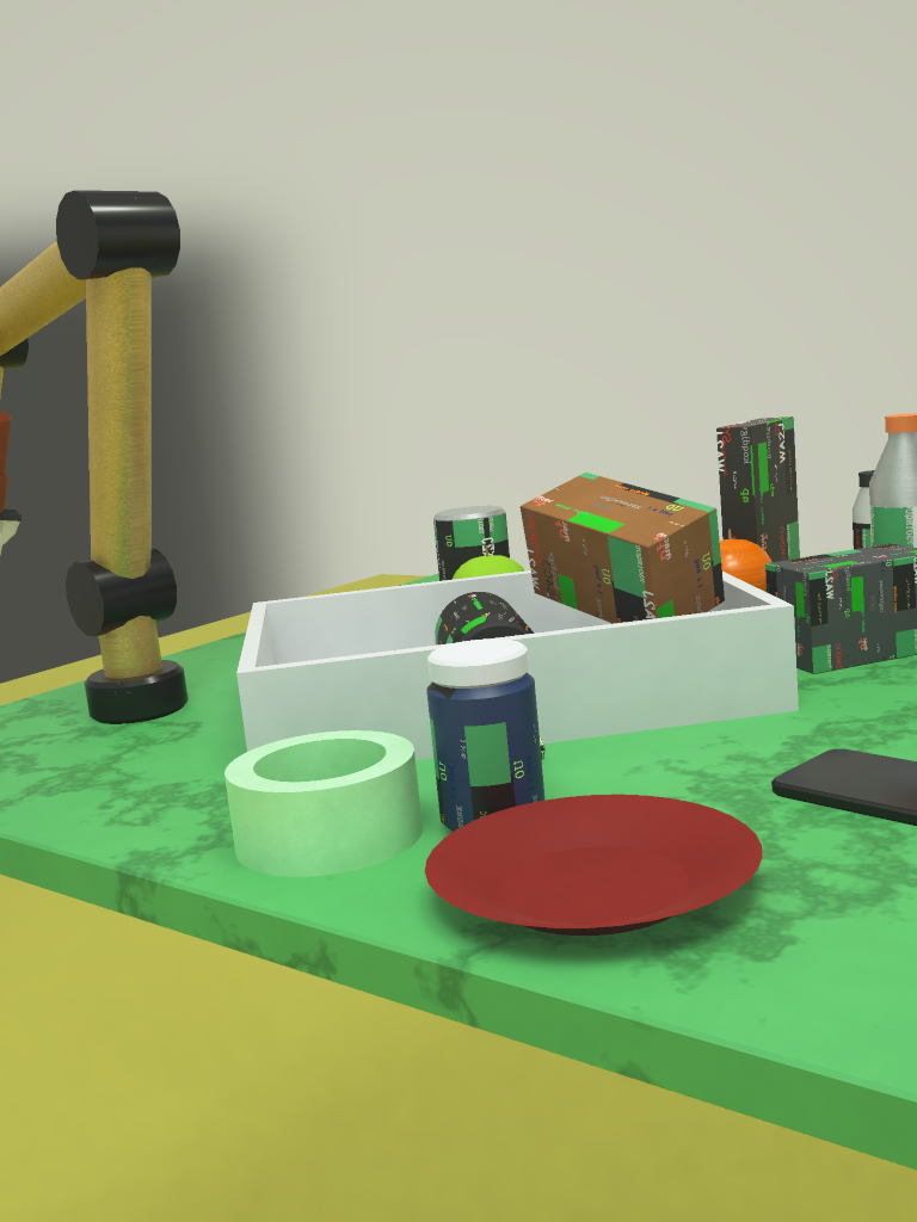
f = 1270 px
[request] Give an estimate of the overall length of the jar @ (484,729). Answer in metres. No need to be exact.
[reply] approximately 0.1 m
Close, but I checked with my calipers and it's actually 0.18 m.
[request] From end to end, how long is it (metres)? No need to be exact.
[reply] 0.18 m
